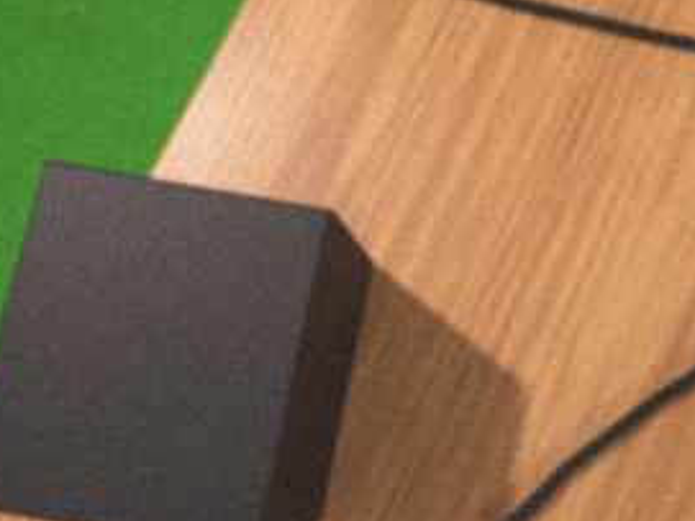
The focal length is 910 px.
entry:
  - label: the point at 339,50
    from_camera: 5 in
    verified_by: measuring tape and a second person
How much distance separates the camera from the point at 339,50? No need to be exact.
5 in

